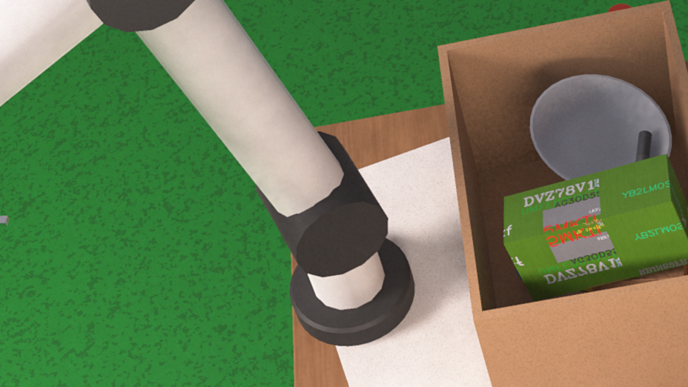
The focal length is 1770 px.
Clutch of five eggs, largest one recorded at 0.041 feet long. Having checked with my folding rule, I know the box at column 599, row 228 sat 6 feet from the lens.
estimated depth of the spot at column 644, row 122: 7 feet
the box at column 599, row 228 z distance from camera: 6 feet
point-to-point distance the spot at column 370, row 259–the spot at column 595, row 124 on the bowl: 1 foot
